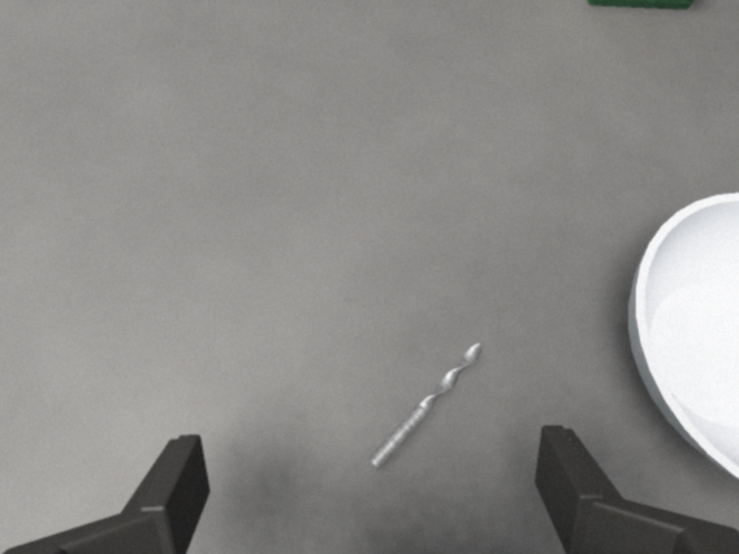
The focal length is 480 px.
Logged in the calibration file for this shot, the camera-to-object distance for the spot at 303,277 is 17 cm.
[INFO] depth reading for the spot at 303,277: 17 cm
